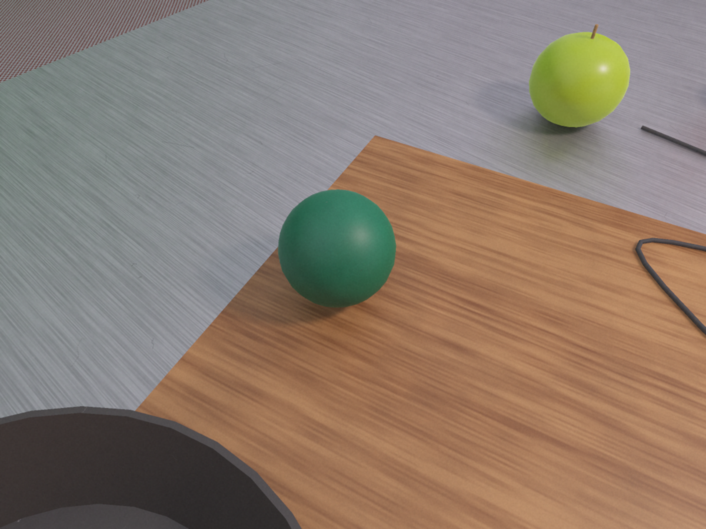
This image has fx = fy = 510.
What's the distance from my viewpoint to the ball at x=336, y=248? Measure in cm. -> ~25.6 centimetres.
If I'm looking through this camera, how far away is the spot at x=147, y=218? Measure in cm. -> ~35.6 centimetres.
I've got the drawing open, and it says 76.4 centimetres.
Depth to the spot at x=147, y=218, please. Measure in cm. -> 76.4 centimetres.
